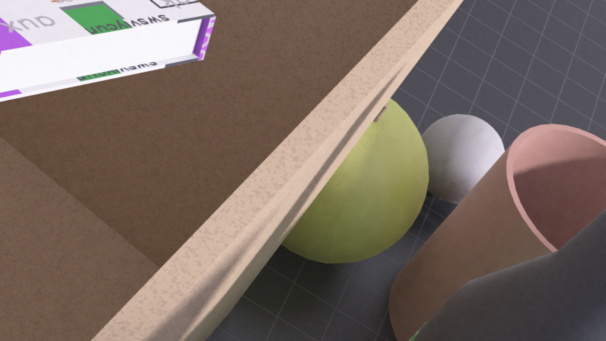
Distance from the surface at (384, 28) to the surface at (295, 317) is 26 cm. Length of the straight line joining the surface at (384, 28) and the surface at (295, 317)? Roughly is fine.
26 cm

